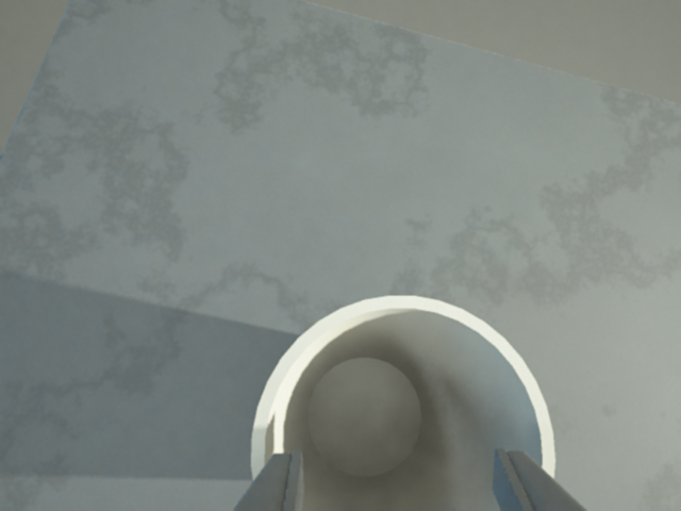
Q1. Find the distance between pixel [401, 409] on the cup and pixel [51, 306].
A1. 14.2 cm

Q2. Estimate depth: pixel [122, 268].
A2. 20.5 cm

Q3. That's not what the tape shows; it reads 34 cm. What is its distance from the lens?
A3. 34 cm

